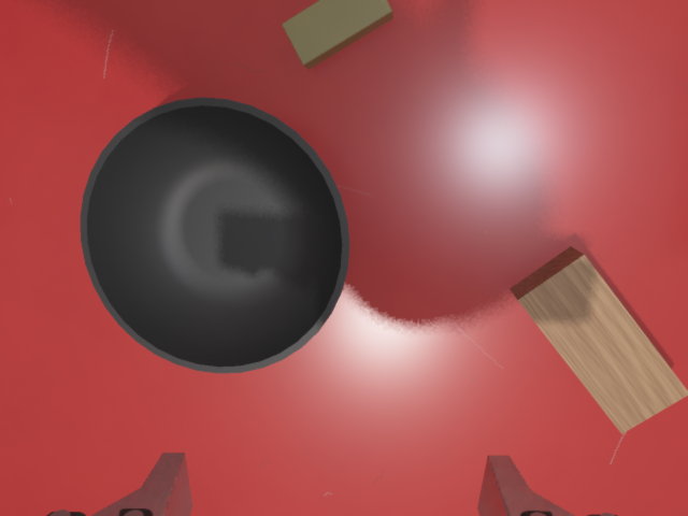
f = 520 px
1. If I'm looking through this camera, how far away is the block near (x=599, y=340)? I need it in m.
It's roughly 0.209 meters from the lens.
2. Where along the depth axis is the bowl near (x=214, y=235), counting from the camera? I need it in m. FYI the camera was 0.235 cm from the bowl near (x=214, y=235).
That 0.235 cm doesn't fit this picture. I'd estimate 0.235 meters.
